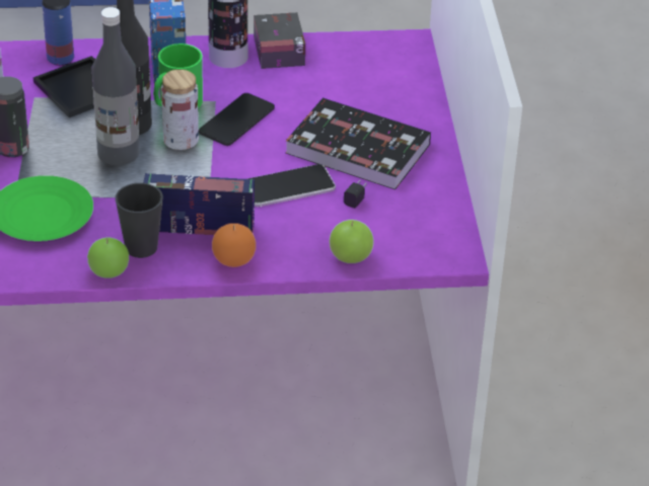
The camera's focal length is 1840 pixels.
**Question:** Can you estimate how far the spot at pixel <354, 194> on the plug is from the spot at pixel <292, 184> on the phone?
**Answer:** 0.12 meters.

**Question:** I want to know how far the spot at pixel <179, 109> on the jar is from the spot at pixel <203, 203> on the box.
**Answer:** 0.24 meters.

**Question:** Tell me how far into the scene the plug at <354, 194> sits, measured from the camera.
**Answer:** 3.2 meters.

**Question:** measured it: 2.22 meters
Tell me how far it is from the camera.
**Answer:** 2.22 meters.

